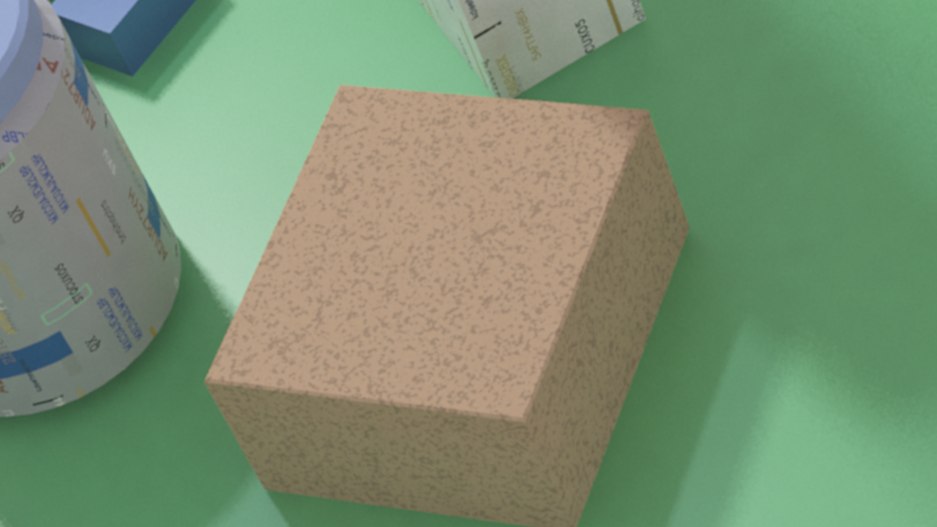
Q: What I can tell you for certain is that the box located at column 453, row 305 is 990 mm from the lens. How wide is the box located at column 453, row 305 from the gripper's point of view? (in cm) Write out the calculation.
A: Distance ~ 99.0 cm (your figure)
Opposite edges: (273, 231), (636, 367)
Span in pixels = sqrt((636 - 273)**2 + (367 - 231)**2) = 388 px
Focal length ~ 3380 px
Actual span = distance * span in pixels / focal length = 99.0 * 388 / 3380 = 11.4 cm
